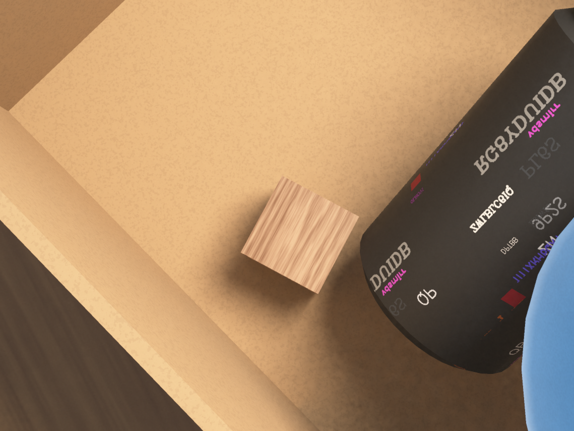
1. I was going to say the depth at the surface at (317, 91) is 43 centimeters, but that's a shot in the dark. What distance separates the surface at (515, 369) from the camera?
Approximately 38.1 centimeters
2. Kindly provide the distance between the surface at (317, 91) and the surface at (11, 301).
Approximately 17.6 centimeters
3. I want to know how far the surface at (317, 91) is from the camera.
Approximately 39.3 centimeters
